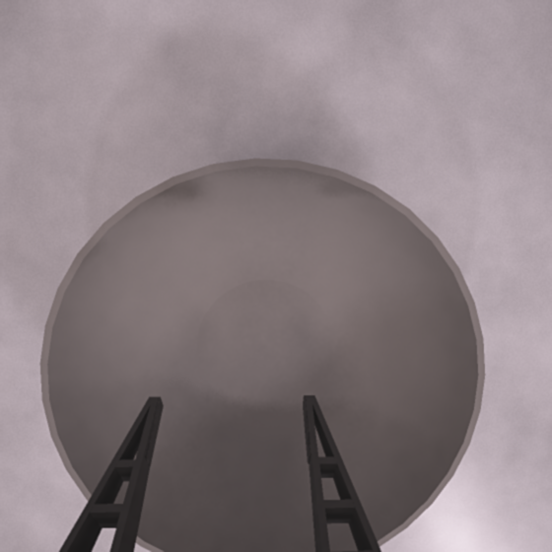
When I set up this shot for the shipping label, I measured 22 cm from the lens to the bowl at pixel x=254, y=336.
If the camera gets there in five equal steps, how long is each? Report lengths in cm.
4.4 centimeters
